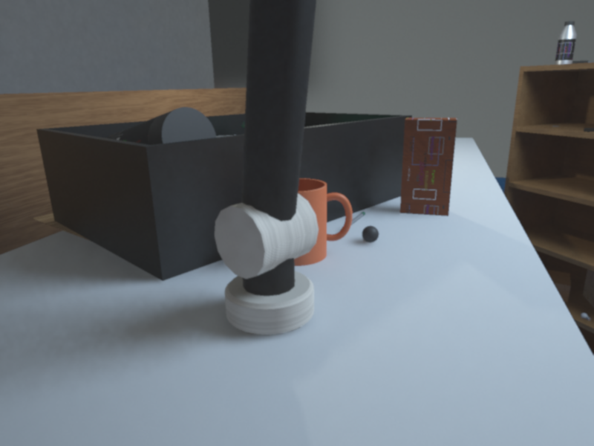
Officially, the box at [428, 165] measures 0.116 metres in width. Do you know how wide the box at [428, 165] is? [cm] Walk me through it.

Actual size ≈ 11.6 cm, as given
There's nothing to calculate: the width is 11.6 cm.
